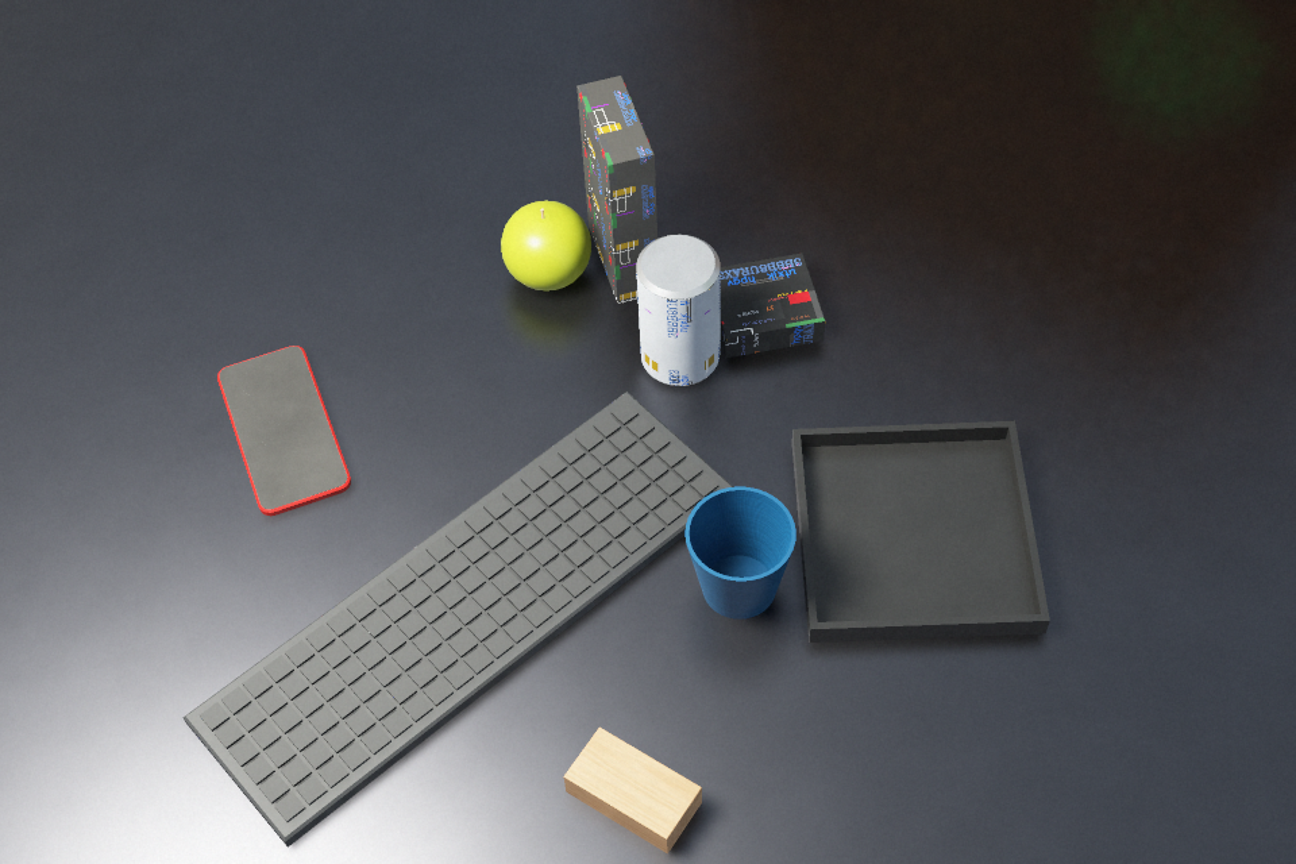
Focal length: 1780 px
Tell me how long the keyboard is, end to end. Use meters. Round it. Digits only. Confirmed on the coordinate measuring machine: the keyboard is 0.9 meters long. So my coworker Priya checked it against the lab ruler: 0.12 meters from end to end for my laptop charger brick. 0.9
